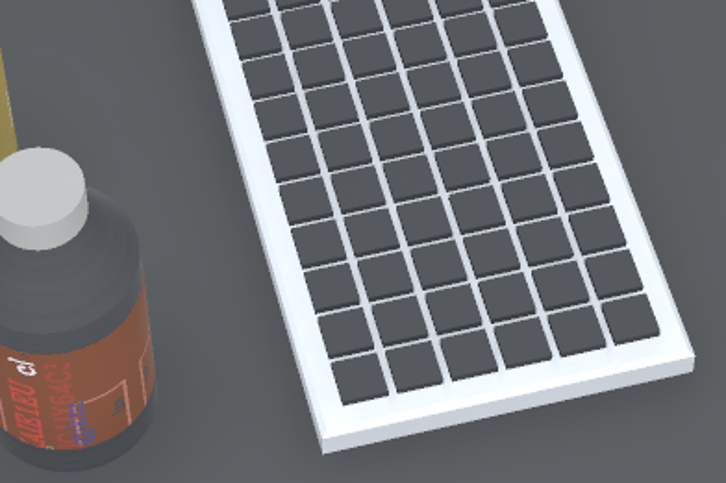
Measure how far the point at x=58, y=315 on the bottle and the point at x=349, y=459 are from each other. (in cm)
about 12.8 centimeters
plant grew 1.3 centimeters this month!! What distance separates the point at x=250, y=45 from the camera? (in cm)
about 106.4 centimeters
